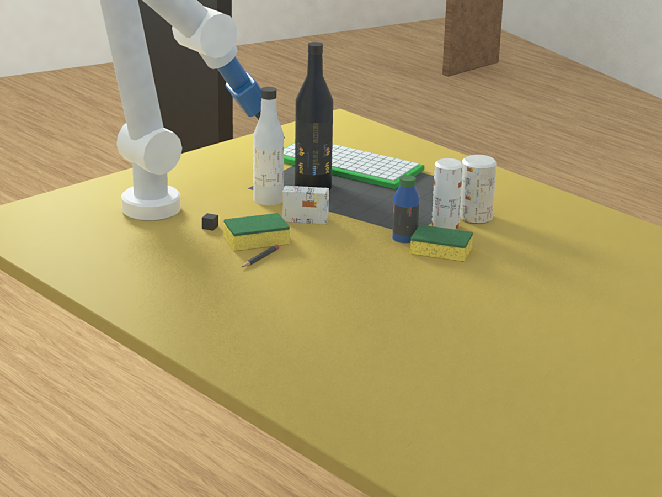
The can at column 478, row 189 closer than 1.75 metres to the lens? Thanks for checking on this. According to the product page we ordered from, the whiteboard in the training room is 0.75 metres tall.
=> no
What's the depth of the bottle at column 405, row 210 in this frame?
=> 2.69 metres
